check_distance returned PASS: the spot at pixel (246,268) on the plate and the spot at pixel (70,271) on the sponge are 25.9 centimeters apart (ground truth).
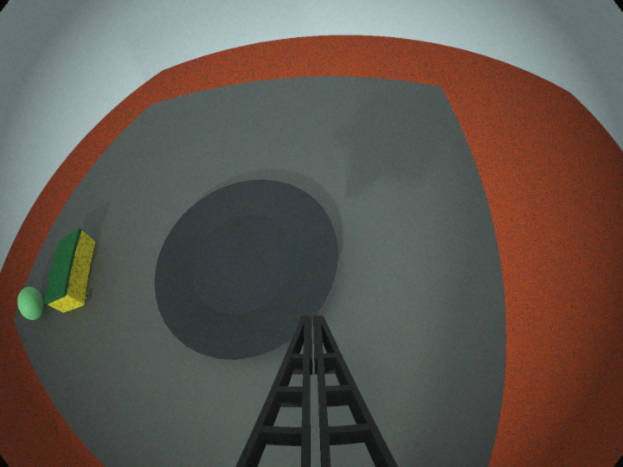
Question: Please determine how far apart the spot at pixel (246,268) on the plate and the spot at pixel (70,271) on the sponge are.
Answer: 25.9 centimeters

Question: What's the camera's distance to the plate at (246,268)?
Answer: Around 20.6 centimeters

